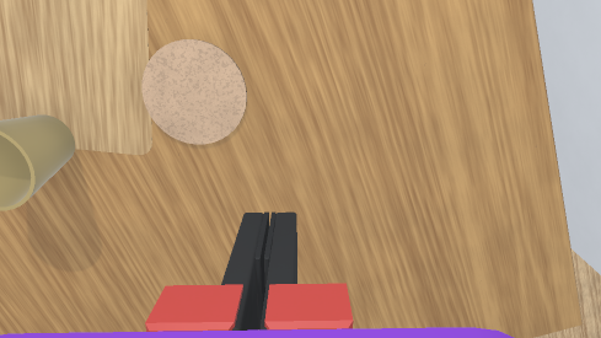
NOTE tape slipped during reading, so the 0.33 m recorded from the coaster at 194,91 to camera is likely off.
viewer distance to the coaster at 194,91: 0.373 m
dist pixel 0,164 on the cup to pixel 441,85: 0.386 m
